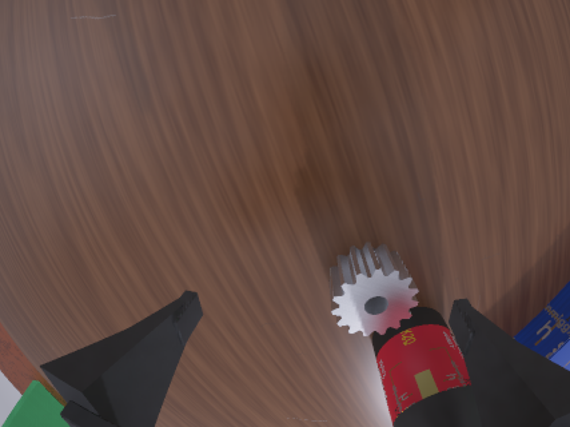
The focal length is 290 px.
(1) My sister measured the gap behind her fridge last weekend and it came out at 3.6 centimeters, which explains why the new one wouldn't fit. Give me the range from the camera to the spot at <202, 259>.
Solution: About 14 centimeters
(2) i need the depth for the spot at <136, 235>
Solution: About 13.9 centimeters
